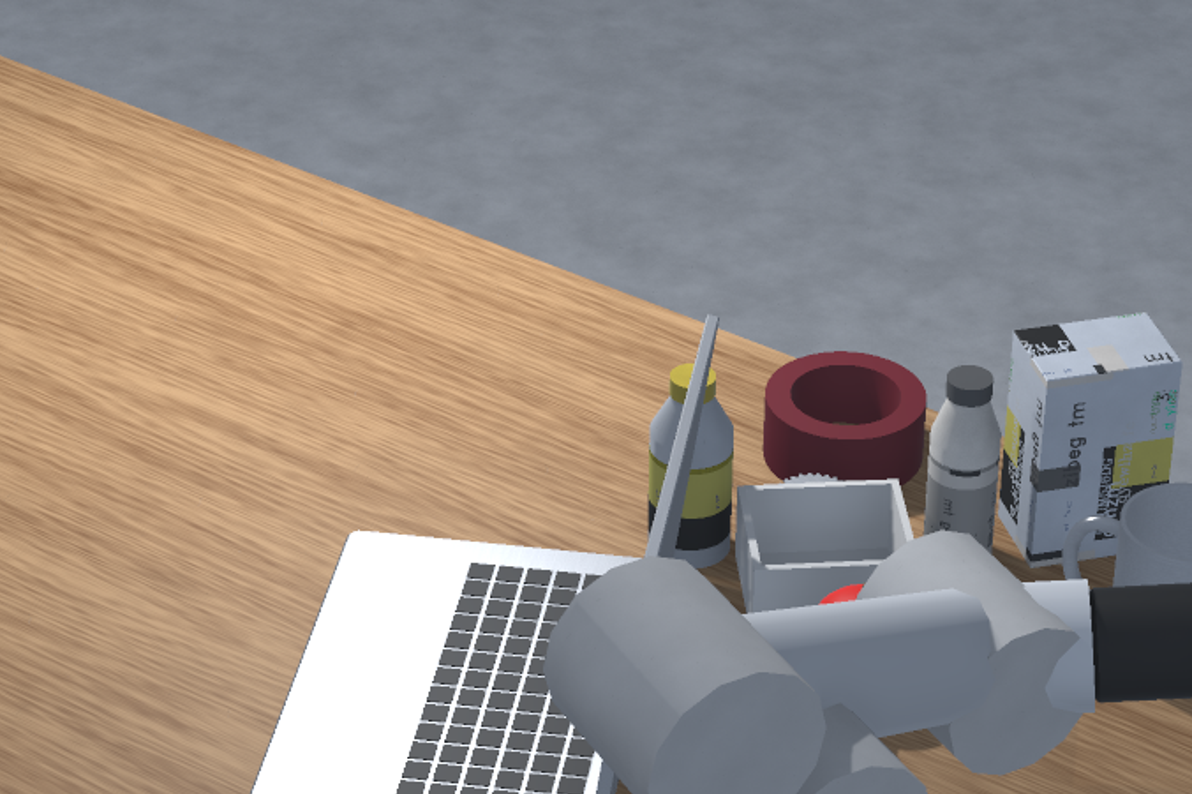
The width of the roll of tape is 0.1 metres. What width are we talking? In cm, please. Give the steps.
Real size = 10.0 cm (given)
Answer: 10.0 cm
